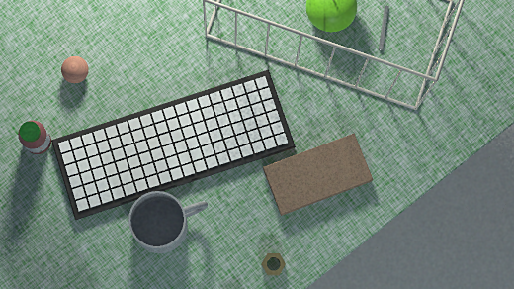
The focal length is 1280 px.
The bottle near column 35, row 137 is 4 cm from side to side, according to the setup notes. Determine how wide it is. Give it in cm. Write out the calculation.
True size ~ 4.0 cm, as given
So the width is 4.0 cm.
